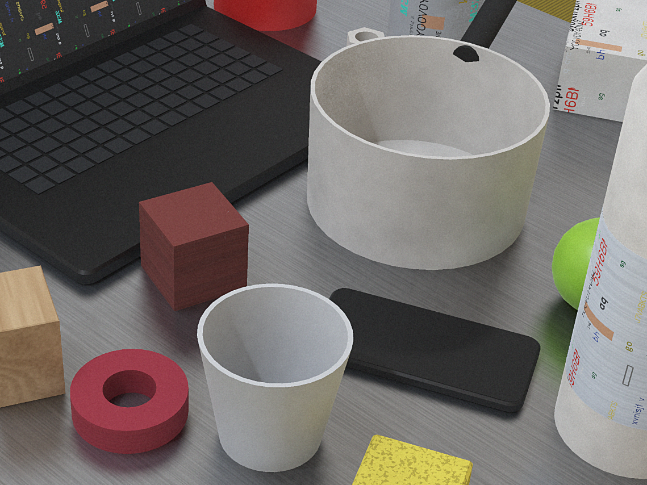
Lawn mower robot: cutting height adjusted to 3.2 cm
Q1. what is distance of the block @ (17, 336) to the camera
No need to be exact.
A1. approximately 74 cm

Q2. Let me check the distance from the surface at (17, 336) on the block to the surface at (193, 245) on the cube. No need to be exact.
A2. approximately 14 cm

